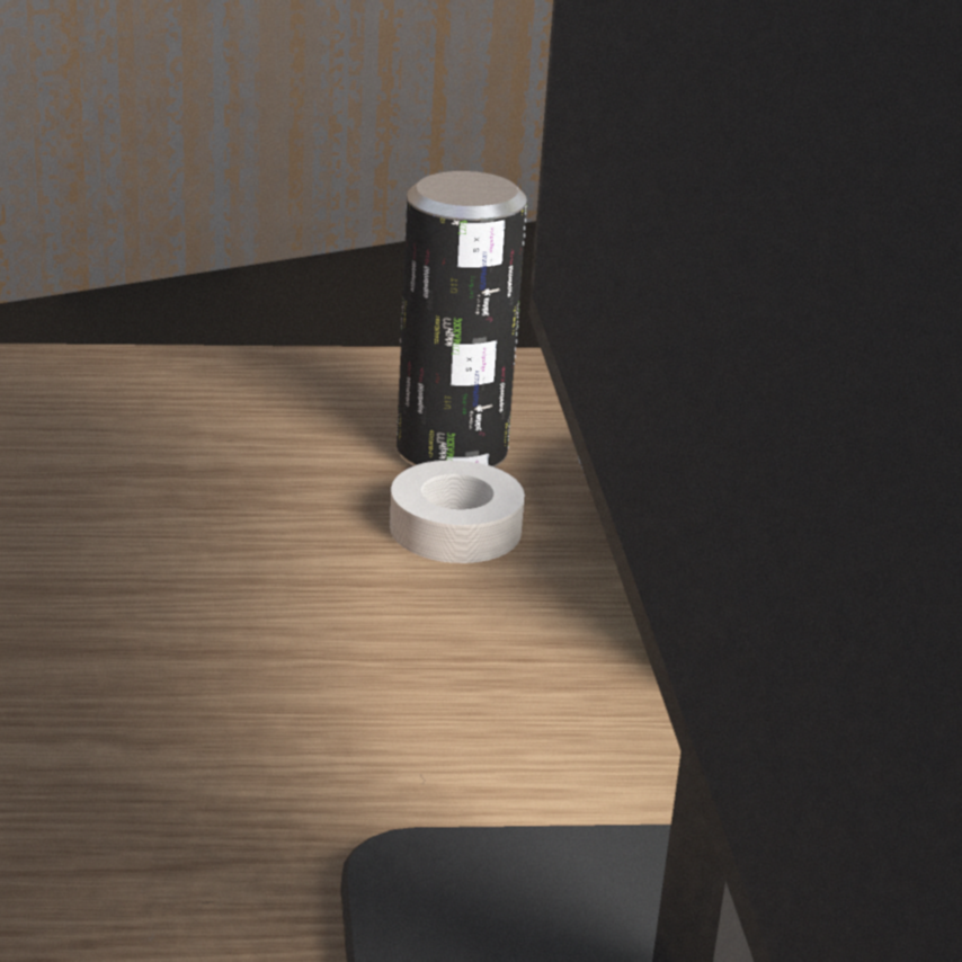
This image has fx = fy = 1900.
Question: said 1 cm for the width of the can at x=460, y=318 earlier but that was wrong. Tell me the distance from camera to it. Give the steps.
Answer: Physical size ≈ 5.2 cm
Edges: (402, 317), (517, 321)
Apparent size = √((517 - 402)² + (321 - 317)²) = 115 px
Distance from the camera = focal length × physical size / apparent size = 1900 × 5.2 / 115 = 85.9 cm
